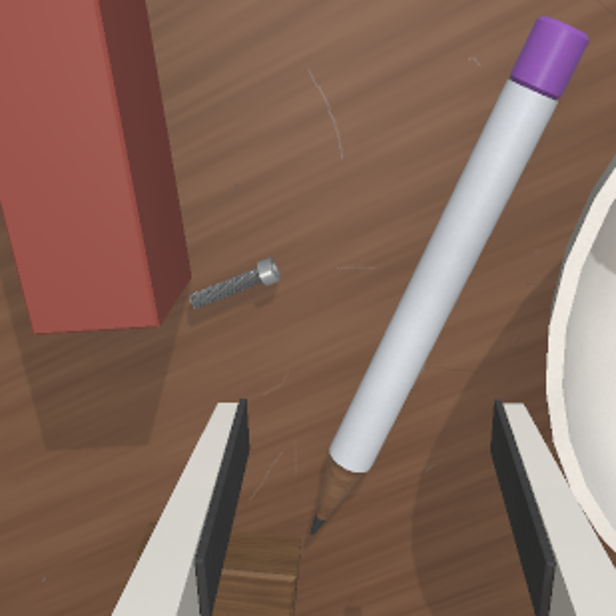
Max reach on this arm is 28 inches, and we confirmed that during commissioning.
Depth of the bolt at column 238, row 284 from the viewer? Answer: 7 inches
